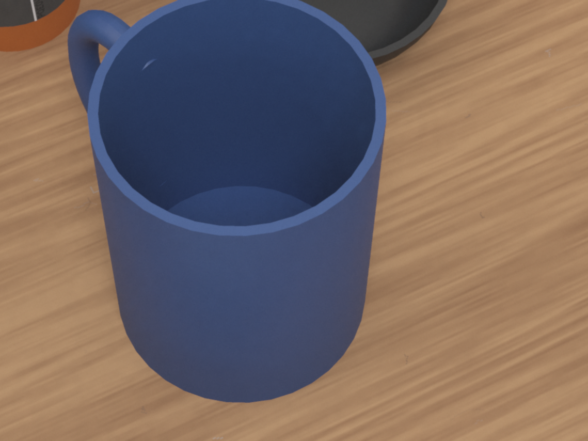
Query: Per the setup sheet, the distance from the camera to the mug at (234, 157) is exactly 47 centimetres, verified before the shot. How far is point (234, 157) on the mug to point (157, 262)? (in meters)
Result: 0.085
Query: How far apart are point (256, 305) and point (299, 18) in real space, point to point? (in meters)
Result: 0.075
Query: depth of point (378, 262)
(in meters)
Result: 0.475
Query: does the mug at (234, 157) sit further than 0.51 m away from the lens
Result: No.
